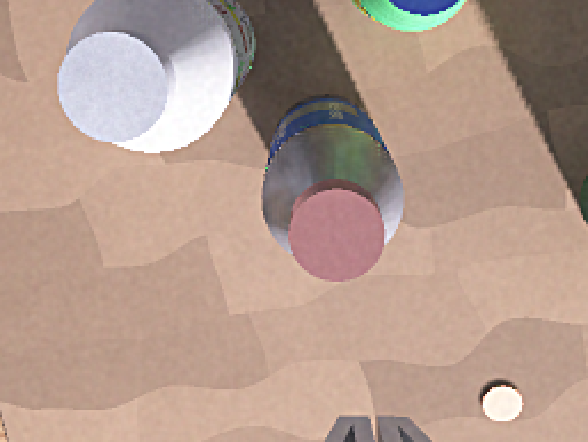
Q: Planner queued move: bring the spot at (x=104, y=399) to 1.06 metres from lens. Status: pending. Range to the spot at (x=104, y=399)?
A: Roughly 0.405 metres.
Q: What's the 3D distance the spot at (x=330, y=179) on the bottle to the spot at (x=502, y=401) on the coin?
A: Roughly 0.209 metres.
